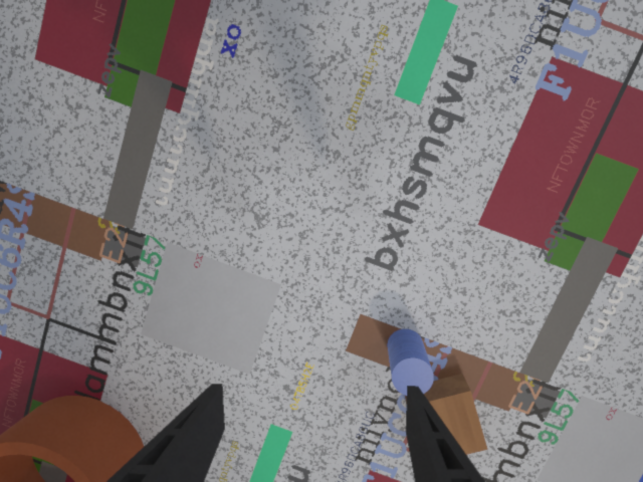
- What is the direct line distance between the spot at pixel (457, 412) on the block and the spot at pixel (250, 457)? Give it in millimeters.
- approximately 144 mm
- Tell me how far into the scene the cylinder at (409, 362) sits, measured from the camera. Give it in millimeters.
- approximately 219 mm
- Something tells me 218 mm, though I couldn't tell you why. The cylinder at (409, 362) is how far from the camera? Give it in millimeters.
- approximately 219 mm
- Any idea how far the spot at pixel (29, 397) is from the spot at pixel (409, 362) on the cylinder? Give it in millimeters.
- approximately 261 mm
